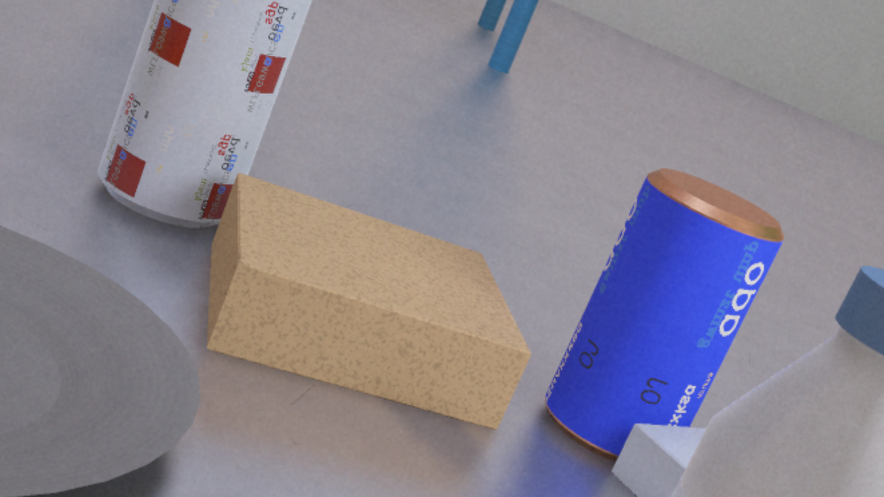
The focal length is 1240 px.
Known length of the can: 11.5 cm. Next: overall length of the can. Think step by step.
Real size = 11.5 cm, as given
So the length is 11.5 cm.
